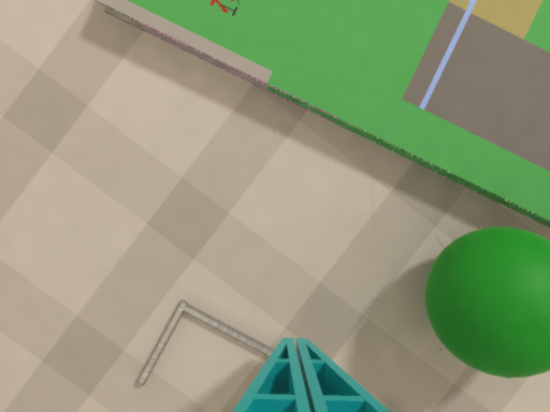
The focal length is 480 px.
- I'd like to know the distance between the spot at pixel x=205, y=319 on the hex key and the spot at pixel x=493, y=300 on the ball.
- 87mm.
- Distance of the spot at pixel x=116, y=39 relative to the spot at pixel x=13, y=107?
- 40mm.
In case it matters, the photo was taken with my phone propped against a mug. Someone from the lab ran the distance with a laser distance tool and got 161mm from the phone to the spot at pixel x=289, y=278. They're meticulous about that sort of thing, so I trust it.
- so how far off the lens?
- 161mm.
